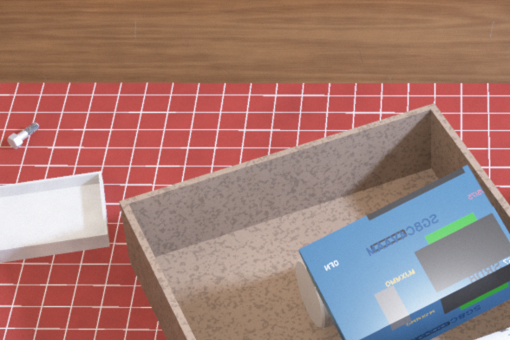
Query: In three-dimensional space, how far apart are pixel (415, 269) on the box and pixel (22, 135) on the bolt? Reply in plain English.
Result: About 0.49m, straight-line.
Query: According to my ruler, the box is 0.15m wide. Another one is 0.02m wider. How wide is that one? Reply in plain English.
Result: That would be 0.17m.
